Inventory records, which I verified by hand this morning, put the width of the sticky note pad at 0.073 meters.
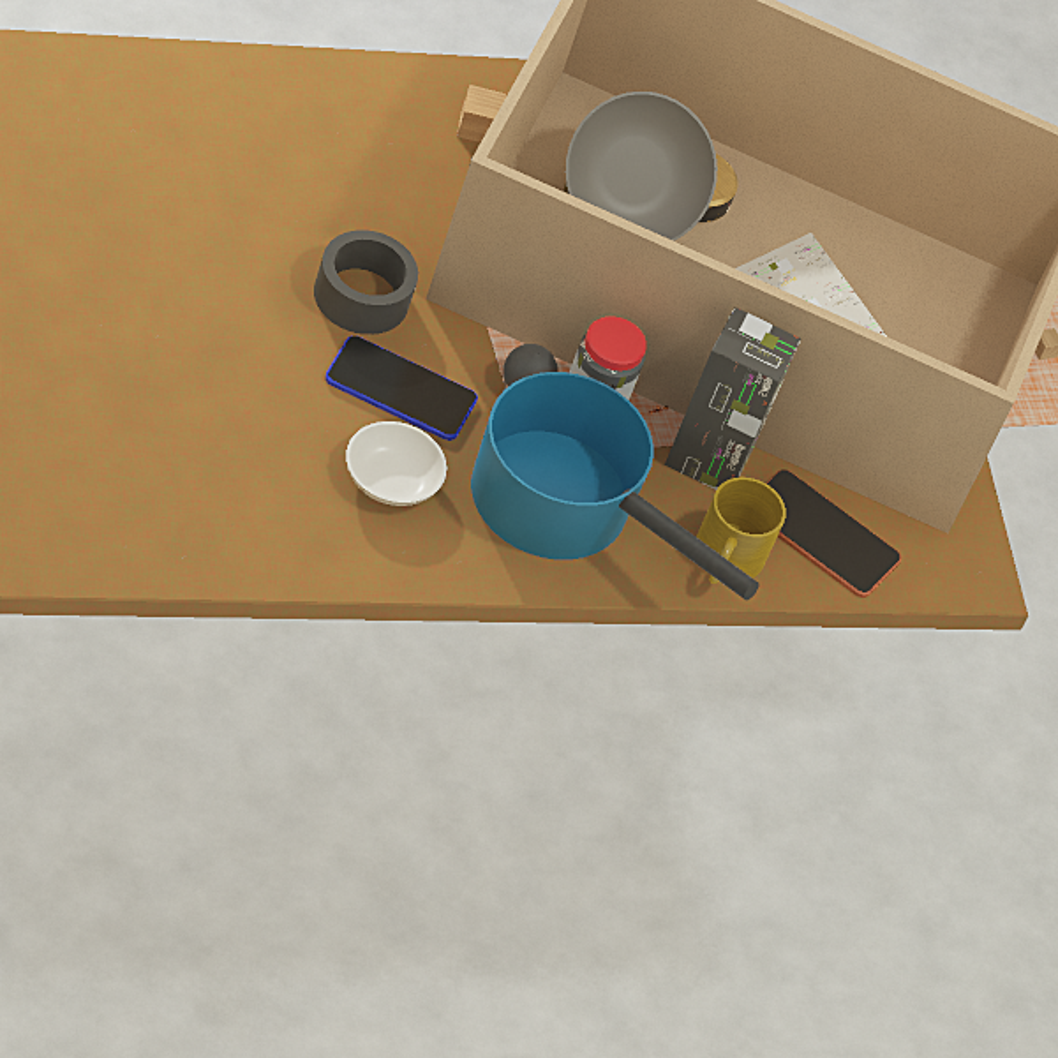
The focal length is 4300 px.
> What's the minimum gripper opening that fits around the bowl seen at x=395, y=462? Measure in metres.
0.1
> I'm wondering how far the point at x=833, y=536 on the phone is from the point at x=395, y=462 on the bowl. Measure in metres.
0.46
